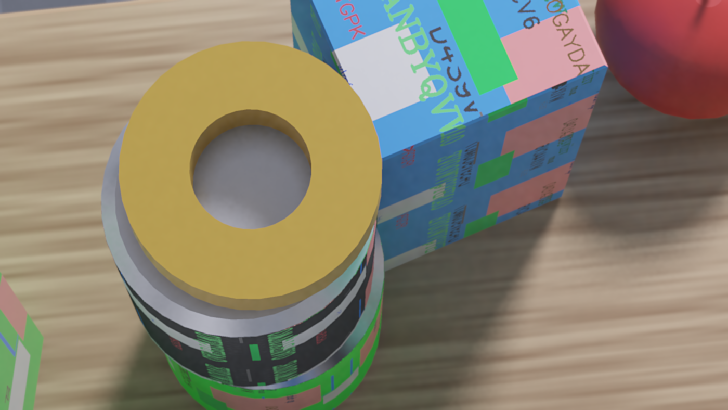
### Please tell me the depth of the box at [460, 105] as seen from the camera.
85.7 cm.

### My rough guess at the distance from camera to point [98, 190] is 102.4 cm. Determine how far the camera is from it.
104.7 cm.

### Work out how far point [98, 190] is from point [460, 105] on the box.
22.4 cm.

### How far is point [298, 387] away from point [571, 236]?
14.8 cm.

